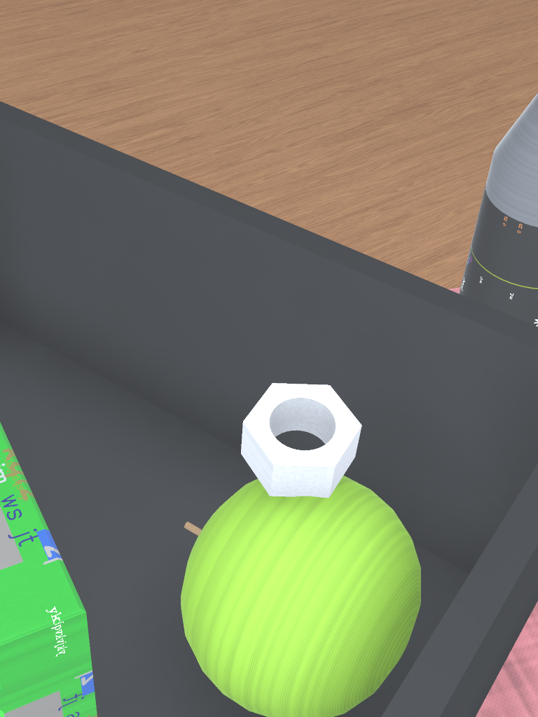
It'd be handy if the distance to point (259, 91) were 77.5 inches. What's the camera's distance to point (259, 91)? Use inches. about 84.5 inches
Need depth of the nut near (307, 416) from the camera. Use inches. about 12.5 inches
